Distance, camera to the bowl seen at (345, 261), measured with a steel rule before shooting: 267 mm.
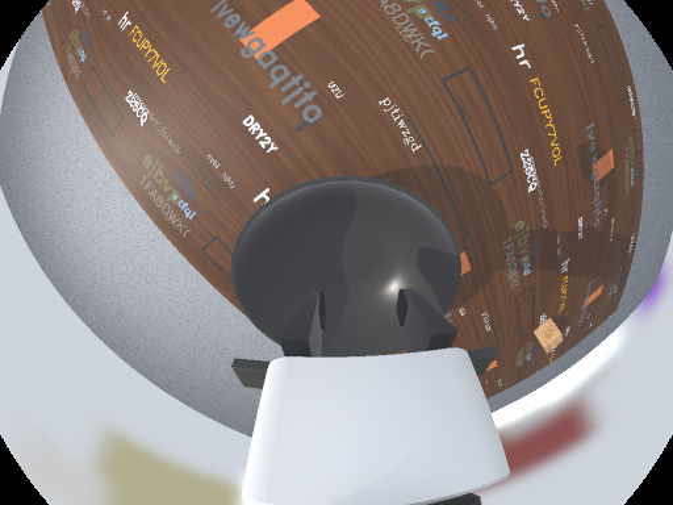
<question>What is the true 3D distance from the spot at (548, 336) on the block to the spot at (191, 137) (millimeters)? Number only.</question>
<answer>654</answer>
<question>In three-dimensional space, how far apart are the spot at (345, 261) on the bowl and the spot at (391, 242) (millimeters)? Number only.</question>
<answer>55</answer>
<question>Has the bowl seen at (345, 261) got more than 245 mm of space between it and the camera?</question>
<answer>yes</answer>
